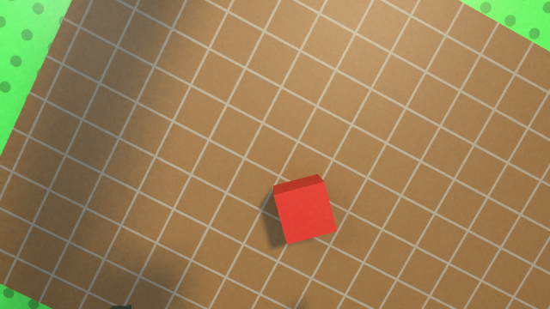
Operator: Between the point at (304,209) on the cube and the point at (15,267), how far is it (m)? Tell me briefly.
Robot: Close to 0.203 m.
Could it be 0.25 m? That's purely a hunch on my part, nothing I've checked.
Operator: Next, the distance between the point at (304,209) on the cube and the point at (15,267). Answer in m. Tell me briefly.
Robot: It's about 0.203 m.
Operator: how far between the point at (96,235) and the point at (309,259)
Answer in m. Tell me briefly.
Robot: About 0.146 m apart.
